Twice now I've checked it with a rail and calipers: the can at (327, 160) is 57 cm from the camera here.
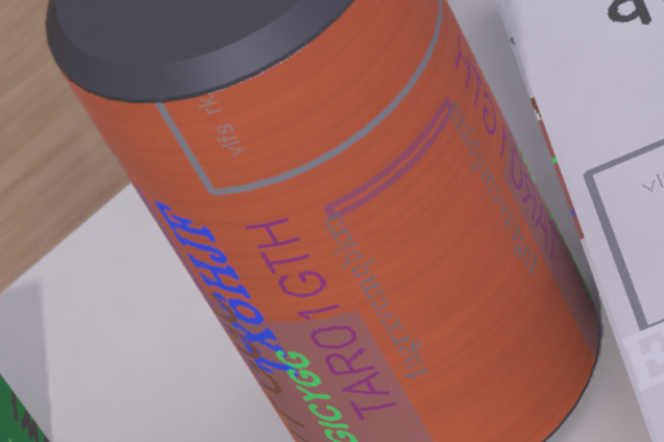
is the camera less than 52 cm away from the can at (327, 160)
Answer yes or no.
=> no
